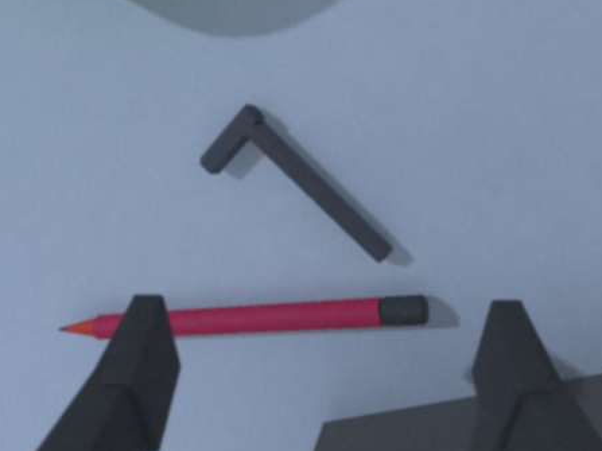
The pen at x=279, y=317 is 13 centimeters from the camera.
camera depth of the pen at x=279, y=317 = 13 centimeters
